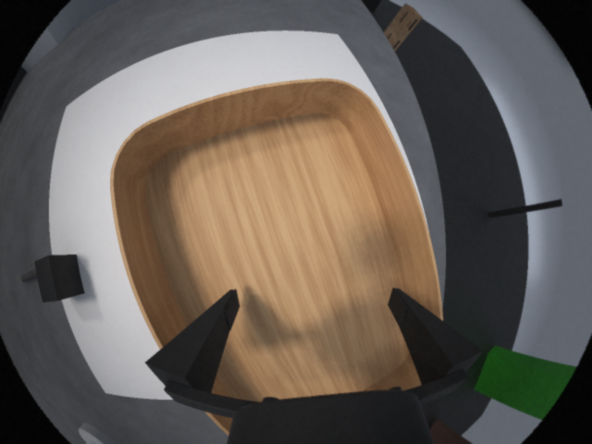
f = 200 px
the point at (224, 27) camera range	0.145 m
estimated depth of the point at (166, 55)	0.127 m
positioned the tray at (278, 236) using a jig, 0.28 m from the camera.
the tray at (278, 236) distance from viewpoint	0.28 m
